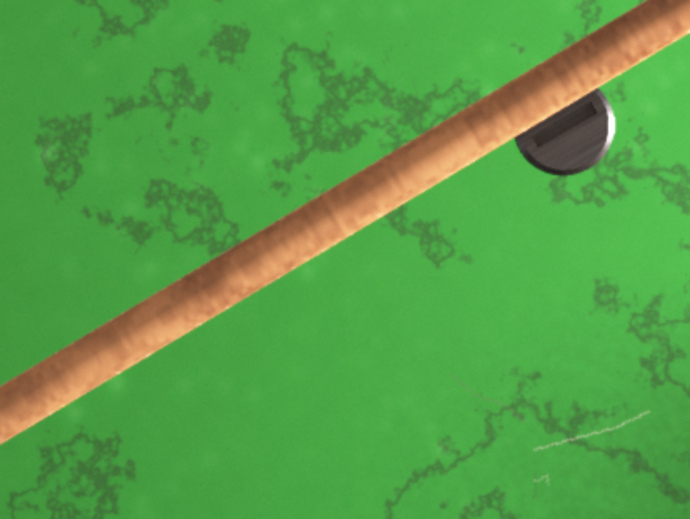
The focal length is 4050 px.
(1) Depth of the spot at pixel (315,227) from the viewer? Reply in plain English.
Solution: About 46.5 in from the camera.
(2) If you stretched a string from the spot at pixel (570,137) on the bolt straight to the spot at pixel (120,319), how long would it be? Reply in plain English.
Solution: Around 5.9 in, point to point.
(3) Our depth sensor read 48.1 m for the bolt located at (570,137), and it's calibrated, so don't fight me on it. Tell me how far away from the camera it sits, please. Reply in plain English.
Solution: That 48.1 m doesn't fit this picture. I'd estimate 48.1 in.
